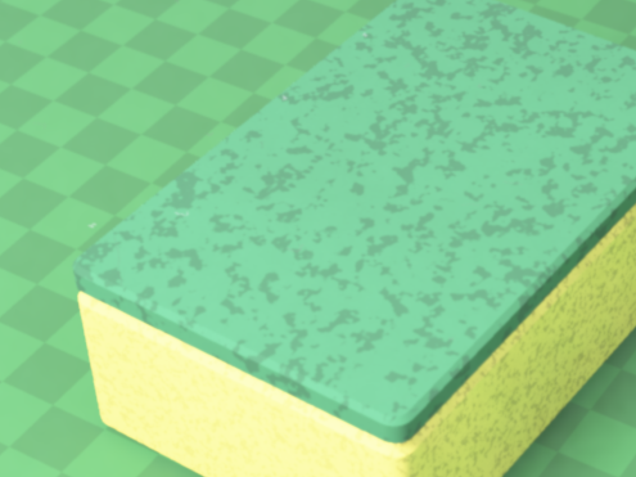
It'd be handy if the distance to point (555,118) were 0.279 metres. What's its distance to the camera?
around 0.354 metres

